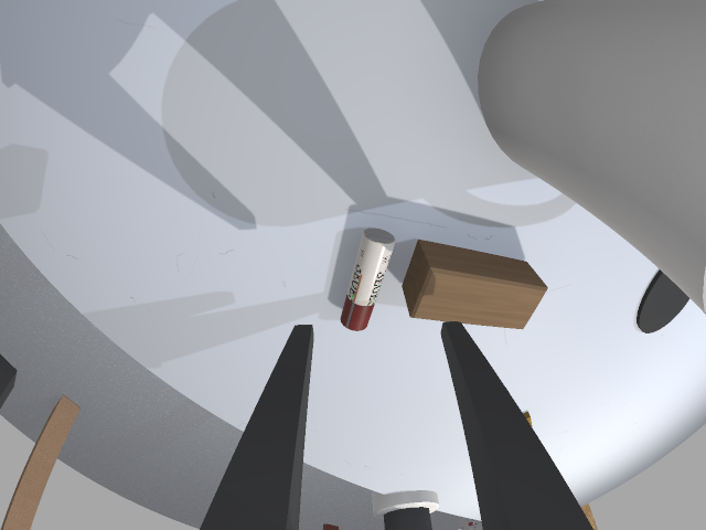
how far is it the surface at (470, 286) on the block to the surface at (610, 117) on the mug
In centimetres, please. 9.2
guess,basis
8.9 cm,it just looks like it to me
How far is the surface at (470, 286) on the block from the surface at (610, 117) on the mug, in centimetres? 9.2
